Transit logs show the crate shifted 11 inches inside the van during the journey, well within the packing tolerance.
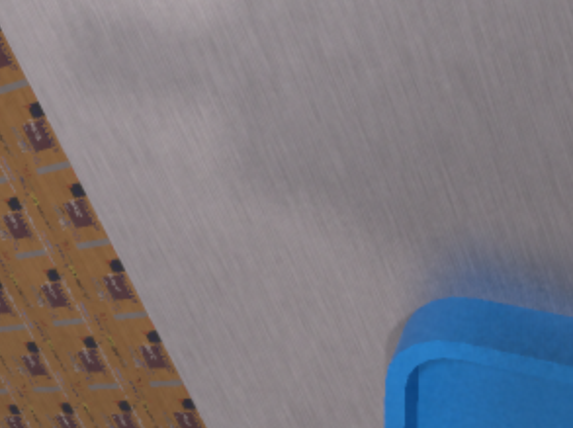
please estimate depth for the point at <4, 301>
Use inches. 71.8
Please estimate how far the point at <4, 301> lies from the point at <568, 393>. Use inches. 66.3
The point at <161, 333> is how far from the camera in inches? 13.4
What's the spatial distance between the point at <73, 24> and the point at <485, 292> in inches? 6
